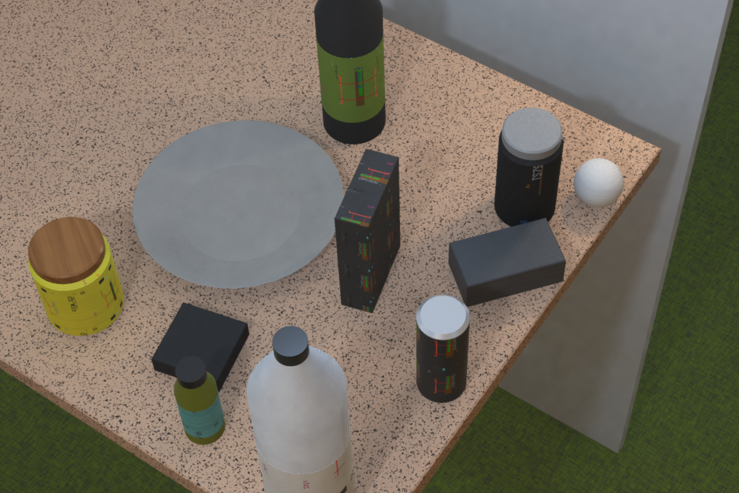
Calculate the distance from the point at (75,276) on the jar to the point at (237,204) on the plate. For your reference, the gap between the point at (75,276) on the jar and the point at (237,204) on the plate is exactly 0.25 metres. 0.25 metres
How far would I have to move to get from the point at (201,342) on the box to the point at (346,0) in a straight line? roughly 0.4 metres
